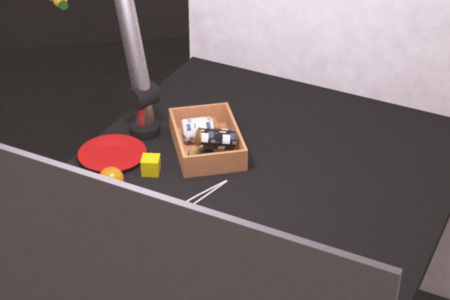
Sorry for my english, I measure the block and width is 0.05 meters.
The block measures 0.05 meters across.
